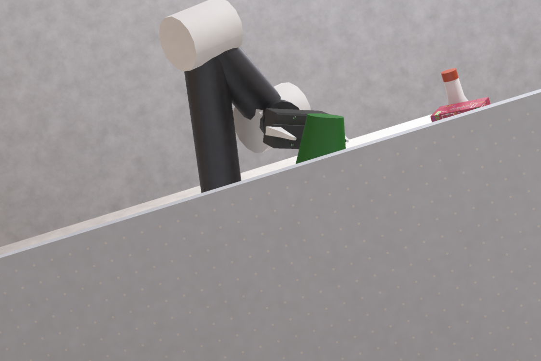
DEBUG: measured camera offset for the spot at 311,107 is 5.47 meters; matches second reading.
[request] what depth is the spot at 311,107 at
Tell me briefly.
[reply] Depth: 5.47 meters.
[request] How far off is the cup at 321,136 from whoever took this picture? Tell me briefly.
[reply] 2.03 meters.
